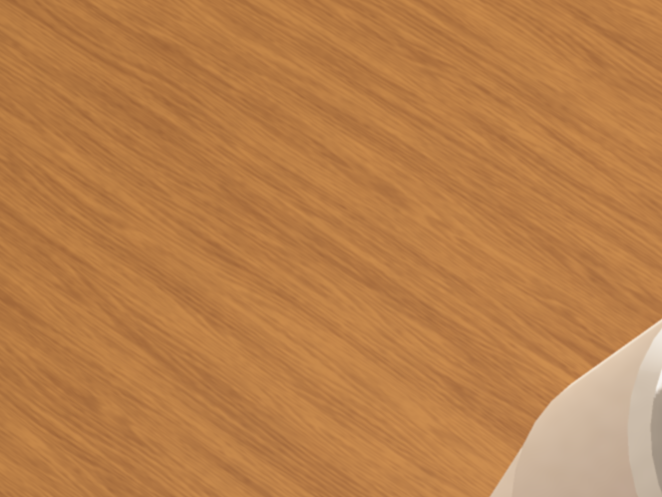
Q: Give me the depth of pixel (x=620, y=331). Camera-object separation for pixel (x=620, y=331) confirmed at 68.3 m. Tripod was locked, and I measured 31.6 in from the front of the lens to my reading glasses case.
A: I think there's been a mix-up: it looks like 68.3 in, not 68.3 m.
